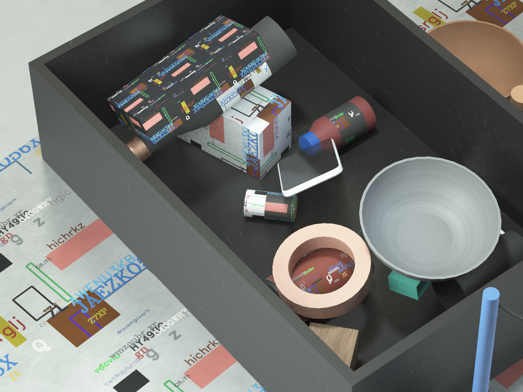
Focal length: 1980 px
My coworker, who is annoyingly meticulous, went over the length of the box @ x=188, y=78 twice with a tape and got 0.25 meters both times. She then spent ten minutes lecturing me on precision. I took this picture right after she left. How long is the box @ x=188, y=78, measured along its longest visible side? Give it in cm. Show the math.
Actual size ≈ 25.0 cm, as given
So the length is 25.0 cm.
